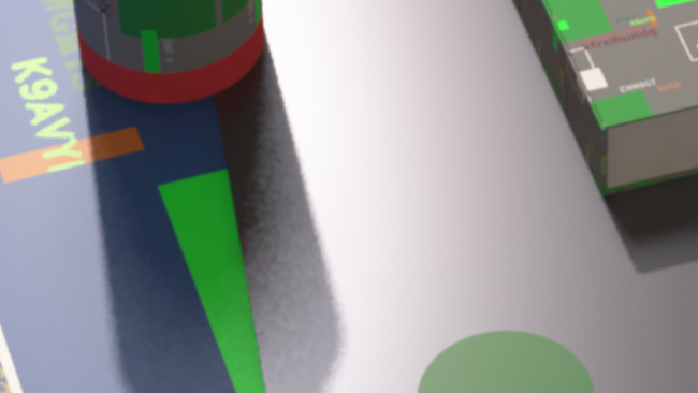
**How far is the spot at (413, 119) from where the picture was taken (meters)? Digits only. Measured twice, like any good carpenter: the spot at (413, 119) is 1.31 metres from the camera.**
1.31

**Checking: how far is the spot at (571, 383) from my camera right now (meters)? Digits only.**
1.2

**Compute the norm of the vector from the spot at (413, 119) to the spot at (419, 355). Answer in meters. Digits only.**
0.1

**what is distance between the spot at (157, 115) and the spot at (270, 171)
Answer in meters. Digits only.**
0.04

